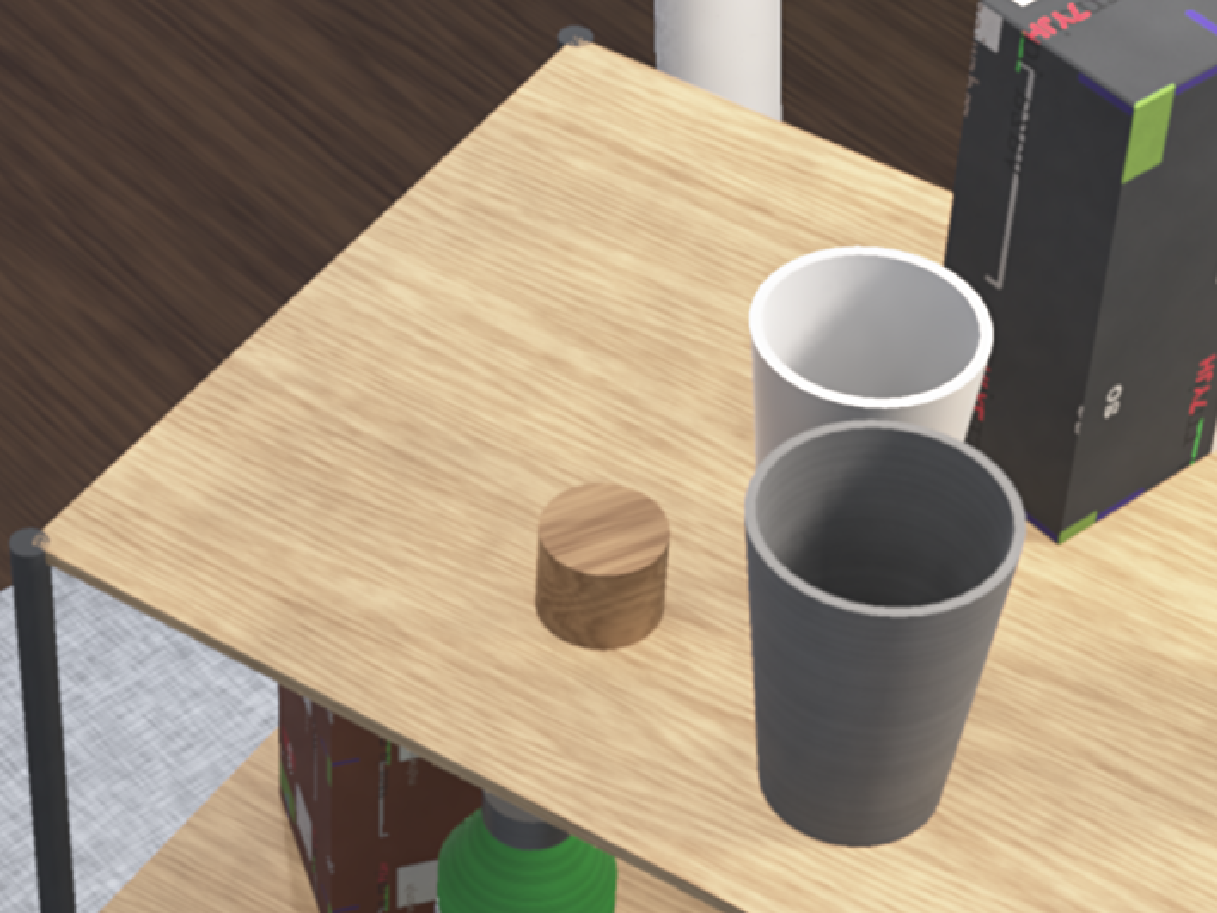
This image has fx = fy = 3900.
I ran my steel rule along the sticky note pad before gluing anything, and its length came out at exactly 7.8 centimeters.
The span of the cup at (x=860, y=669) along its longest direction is 11.8 centimeters.
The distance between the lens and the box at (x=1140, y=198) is 109 centimeters.
